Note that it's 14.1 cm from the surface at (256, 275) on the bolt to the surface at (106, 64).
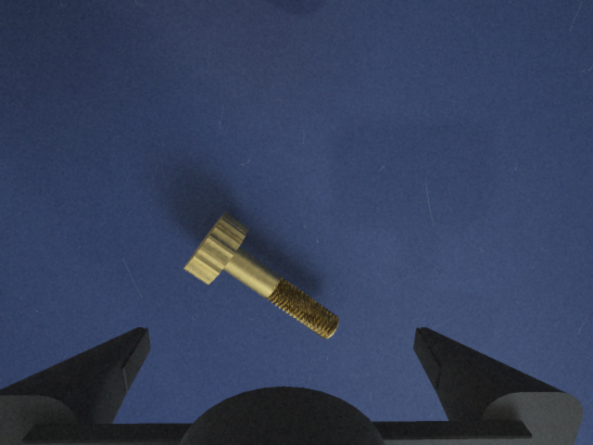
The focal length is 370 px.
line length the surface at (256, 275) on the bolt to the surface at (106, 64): 14.1 cm
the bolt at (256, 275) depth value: 21.2 cm
